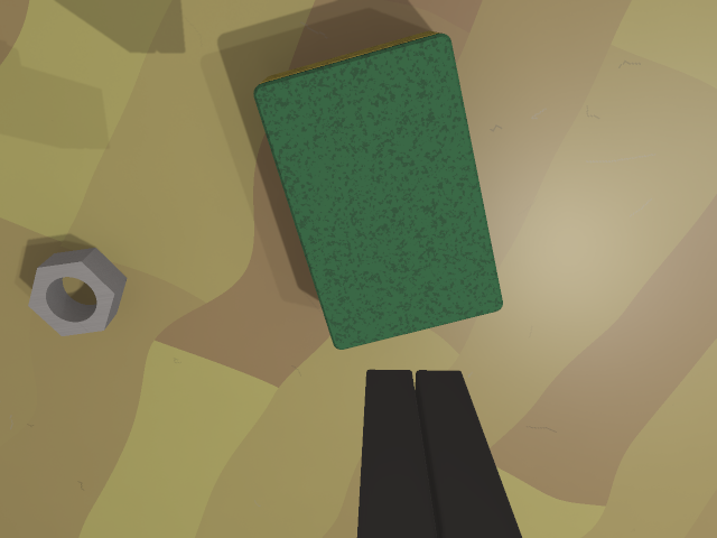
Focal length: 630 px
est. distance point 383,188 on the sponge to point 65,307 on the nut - 15.1 centimetres
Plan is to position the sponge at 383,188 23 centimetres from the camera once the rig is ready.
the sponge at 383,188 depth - 23.2 centimetres
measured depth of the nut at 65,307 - 27.5 centimetres
